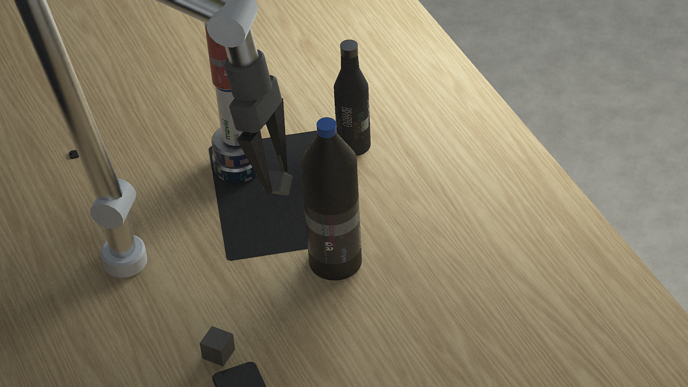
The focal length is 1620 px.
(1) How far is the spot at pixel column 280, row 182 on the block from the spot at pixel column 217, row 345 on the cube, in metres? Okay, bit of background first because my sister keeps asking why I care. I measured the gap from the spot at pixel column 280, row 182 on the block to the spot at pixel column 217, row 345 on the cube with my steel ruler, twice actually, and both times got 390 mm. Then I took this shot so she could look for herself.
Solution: 0.39 m
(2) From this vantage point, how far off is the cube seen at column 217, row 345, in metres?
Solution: 3.48 m
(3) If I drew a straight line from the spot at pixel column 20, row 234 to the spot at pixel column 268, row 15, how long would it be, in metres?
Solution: 0.96 m
